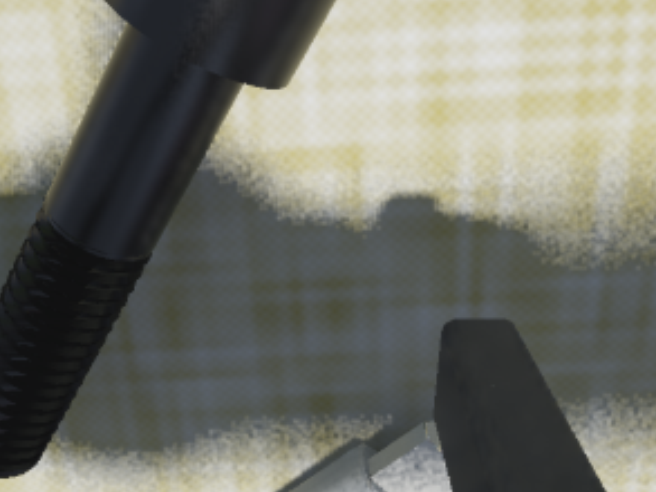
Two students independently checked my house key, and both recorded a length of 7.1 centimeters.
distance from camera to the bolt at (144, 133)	11.8 centimeters
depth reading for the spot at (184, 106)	11.7 centimeters
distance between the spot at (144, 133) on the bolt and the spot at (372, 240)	5.3 centimeters
